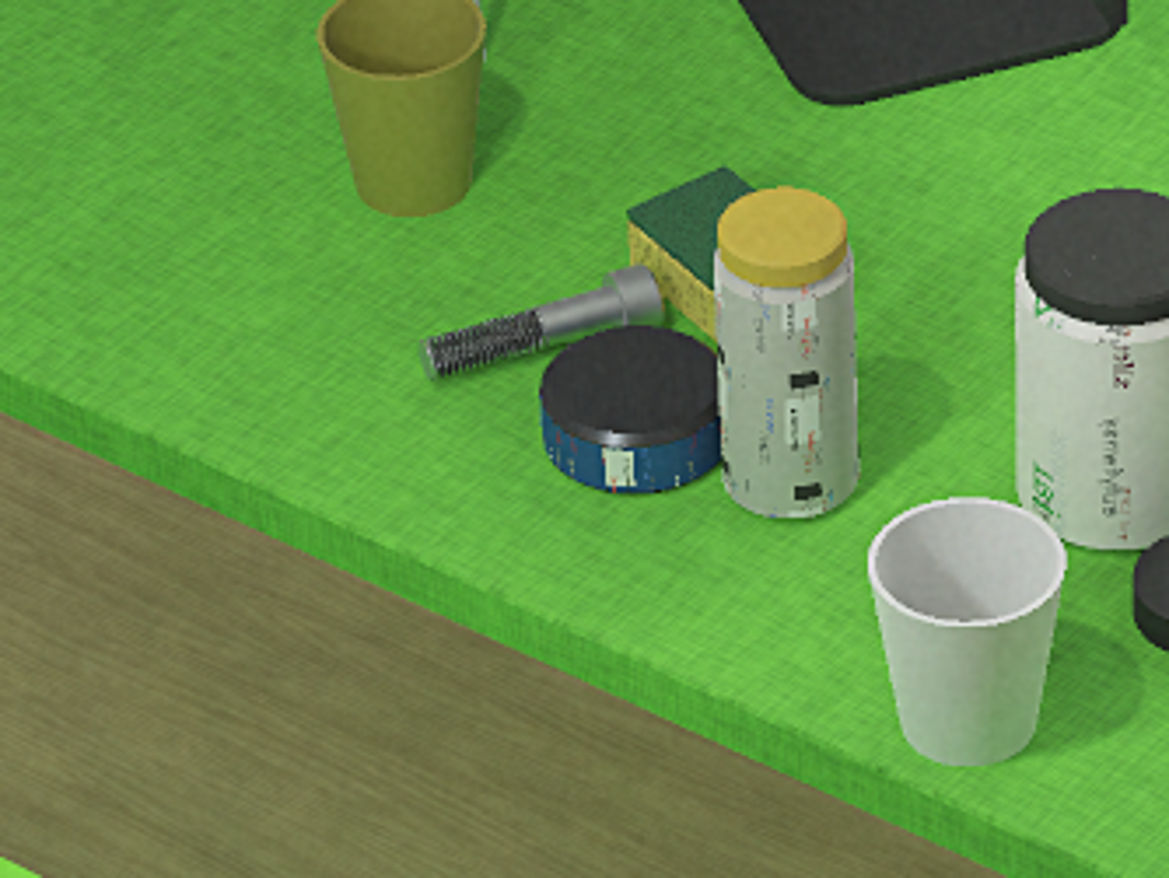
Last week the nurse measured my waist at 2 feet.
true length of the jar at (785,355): 0.5 feet
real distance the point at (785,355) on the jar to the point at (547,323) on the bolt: 0.6 feet
